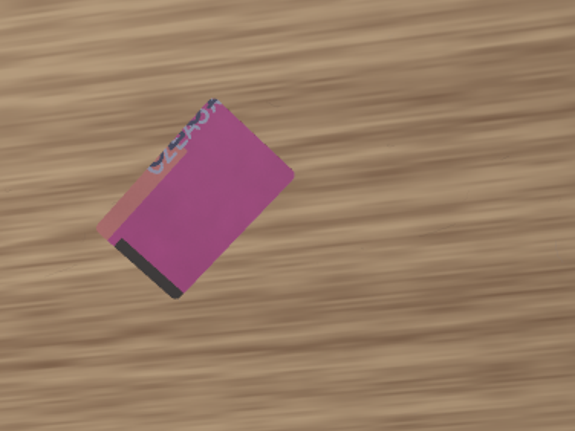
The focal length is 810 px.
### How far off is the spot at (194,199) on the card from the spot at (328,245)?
2.7 inches

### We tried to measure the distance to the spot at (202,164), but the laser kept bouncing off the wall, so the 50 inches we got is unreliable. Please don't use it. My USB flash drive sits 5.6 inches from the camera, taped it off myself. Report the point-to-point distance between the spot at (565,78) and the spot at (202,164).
6.6 inches

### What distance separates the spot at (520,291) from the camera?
15.7 inches

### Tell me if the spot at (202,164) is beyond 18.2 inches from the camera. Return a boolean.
False

